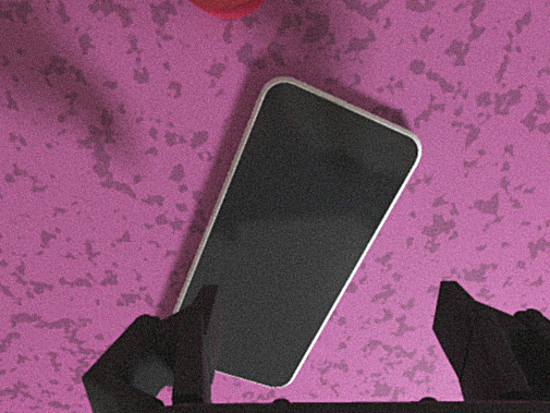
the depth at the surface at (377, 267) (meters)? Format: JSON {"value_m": 0.195}
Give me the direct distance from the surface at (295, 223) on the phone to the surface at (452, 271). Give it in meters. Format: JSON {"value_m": 0.09}
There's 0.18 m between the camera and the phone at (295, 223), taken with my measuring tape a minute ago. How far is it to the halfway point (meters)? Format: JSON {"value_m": 0.09}
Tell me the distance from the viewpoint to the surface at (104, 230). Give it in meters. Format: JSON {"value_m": 0.188}
